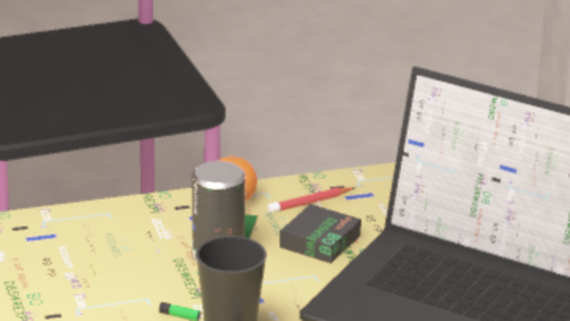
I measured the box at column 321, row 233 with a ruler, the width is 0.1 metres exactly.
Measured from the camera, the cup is 2.98 metres away.
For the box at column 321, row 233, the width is 0.1 metres.
